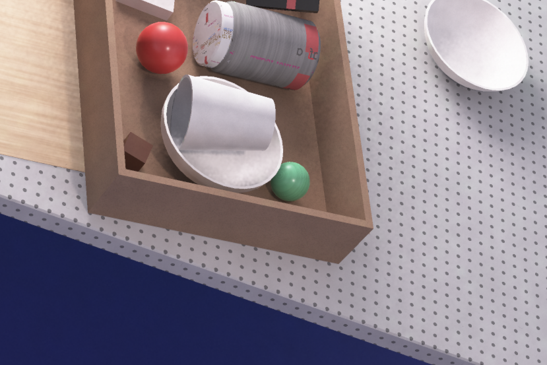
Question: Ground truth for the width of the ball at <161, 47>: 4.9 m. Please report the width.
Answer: Roughly 0.06 m. The 4.9 m figure must have the wrong number or unit.

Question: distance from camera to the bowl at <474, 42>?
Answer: Depth: 2.9 m.

